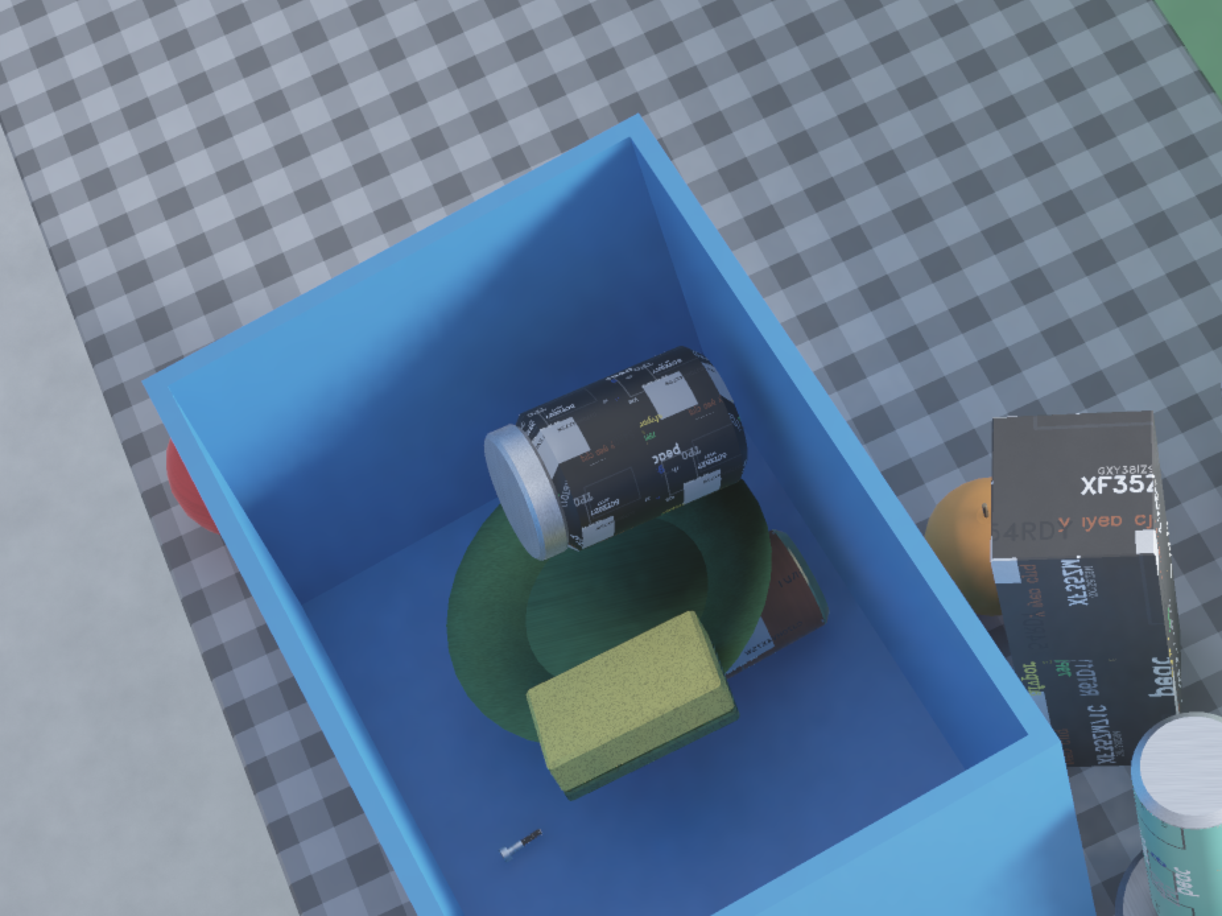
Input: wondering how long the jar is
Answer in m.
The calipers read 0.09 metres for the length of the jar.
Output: 0.09 metres
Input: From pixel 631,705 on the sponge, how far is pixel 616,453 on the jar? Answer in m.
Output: 0.09 metres
